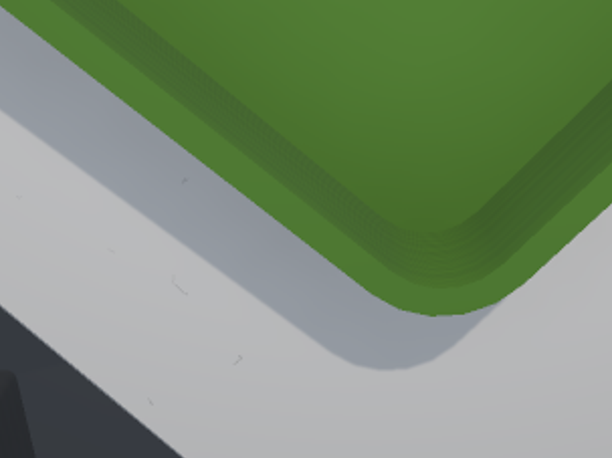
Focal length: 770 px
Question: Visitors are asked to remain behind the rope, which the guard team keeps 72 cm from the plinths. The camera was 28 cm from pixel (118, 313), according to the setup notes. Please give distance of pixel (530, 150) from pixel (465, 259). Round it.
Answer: 4 cm

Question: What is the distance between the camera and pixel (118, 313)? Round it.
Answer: 28 cm

